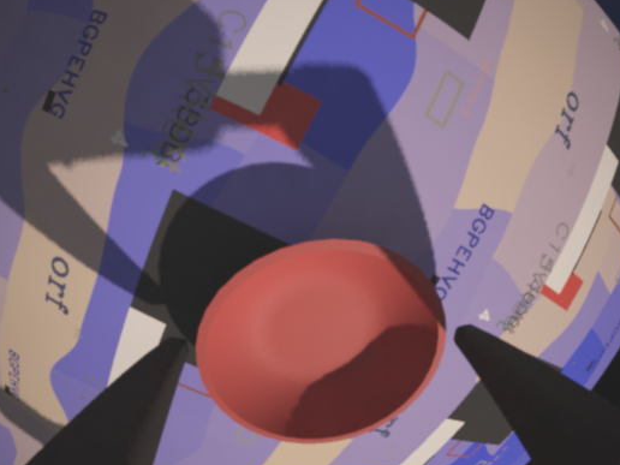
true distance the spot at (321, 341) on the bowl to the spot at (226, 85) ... 9.6 cm
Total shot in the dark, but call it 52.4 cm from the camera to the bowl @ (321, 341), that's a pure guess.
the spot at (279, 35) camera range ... 9.6 cm
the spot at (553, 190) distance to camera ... 12.2 cm
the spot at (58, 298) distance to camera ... 11.2 cm
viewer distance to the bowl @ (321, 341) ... 12.3 cm
